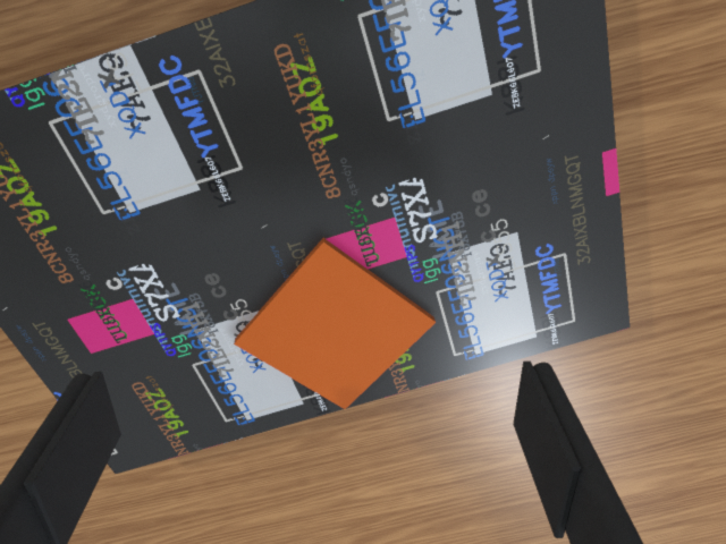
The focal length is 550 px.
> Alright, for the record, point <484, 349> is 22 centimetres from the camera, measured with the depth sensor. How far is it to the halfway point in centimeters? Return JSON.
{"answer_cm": 11}
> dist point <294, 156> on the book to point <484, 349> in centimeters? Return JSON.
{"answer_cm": 11}
